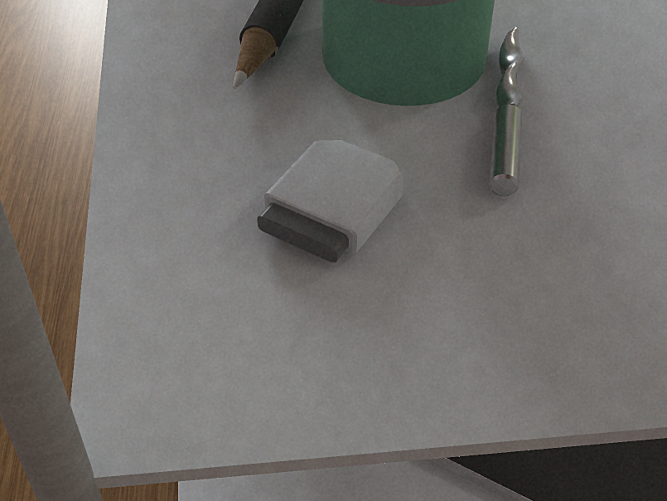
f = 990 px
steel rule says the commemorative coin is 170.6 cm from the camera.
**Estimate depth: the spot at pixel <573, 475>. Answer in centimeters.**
Roughly 51 cm.

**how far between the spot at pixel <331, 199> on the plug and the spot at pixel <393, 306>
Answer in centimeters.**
Roughly 3.9 cm.

